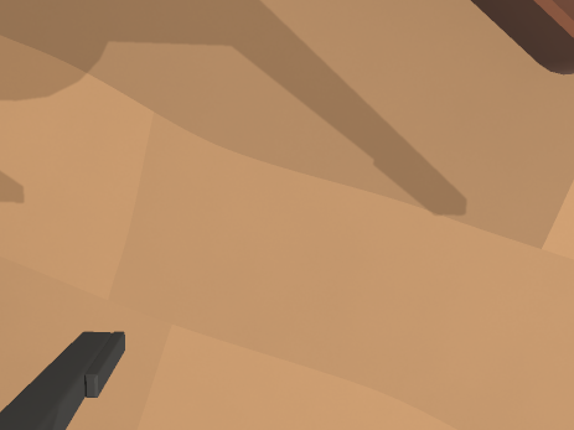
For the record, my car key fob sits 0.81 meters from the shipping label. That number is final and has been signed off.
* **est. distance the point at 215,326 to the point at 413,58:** 0.091 meters
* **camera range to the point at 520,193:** 0.171 meters
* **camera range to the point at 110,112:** 0.164 meters
